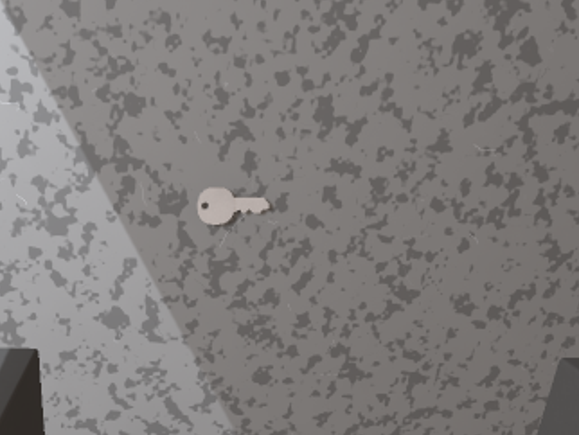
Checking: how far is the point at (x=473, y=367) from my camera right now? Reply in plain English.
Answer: The point at (x=473, y=367) sits about 37.6 cm away.
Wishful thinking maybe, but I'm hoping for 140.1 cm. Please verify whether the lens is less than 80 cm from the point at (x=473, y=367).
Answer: yes
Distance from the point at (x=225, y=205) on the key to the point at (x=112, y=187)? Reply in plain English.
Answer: They're about 6.1 cm apart.
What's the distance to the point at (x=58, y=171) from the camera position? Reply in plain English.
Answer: Roughly 29.5 cm.
